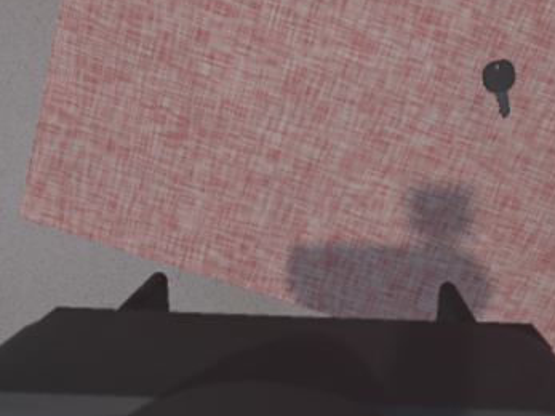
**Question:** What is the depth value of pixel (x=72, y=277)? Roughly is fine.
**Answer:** 1.22 meters.

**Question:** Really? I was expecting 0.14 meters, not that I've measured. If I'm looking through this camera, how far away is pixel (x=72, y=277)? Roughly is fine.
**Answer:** Around 1.22 meters.

